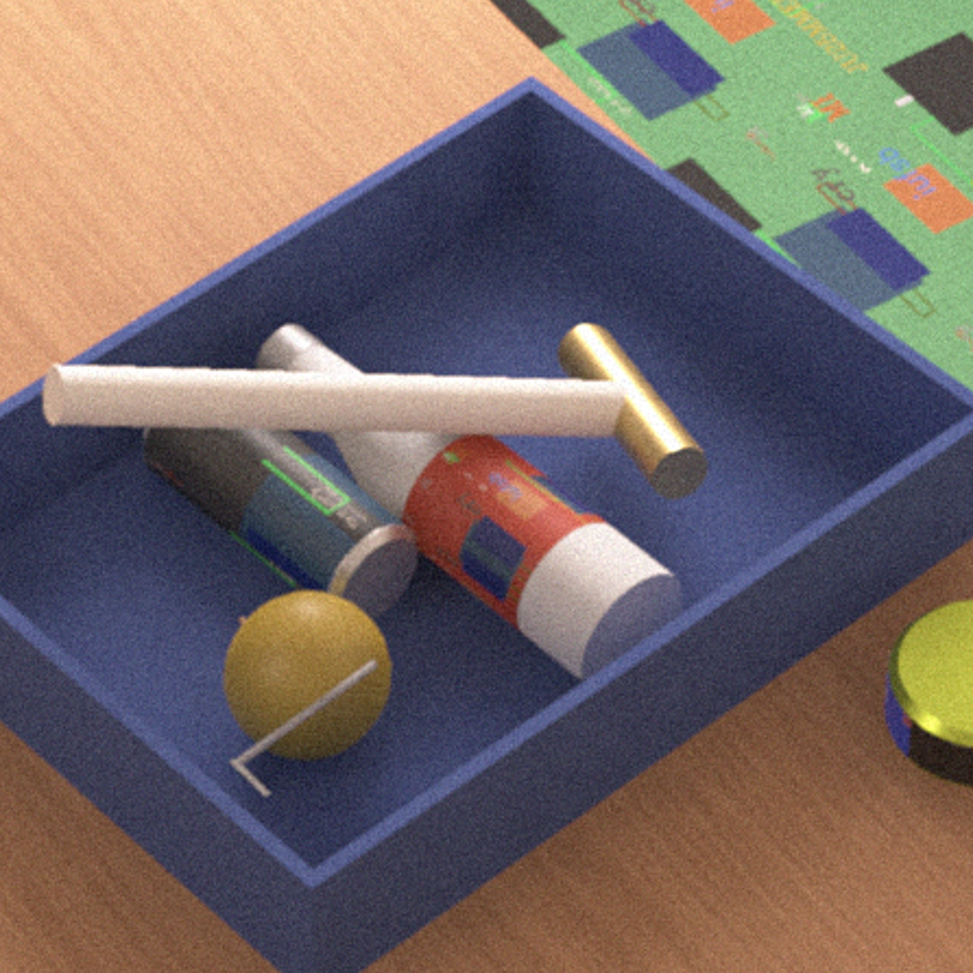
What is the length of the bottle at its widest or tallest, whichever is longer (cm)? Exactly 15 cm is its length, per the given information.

15 cm.

